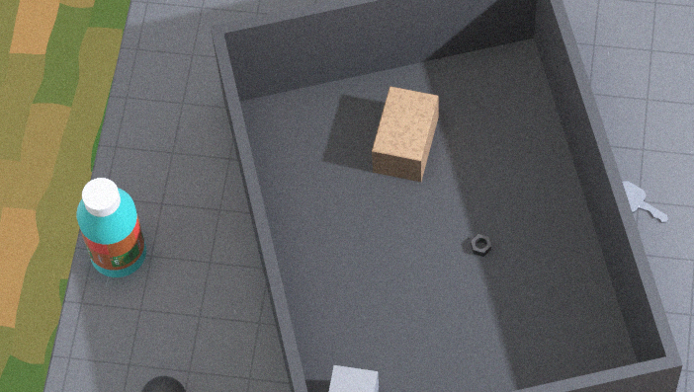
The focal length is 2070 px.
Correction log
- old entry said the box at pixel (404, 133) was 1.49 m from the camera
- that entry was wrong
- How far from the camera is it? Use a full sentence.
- The distance from the camera to the box at pixel (404, 133) is 1.82 m.
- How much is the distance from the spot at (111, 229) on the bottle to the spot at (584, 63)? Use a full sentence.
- From the spot at (111, 229) on the bottle to the spot at (584, 63) it is 0.47 m.
